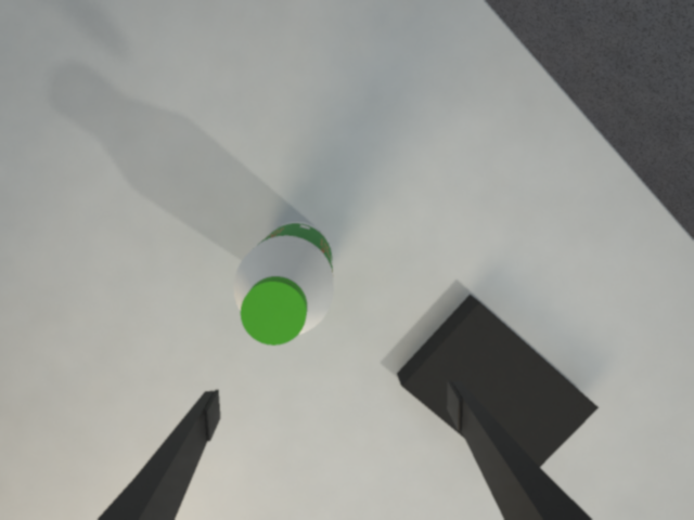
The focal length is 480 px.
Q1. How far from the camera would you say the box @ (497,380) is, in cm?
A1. Close to 38.6 centimeters.

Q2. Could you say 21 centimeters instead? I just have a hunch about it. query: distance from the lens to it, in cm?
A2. Estimated at 38.6 centimeters.

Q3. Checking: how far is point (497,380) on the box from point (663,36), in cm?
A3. Roughly 61.5 centimeters in a straight line.

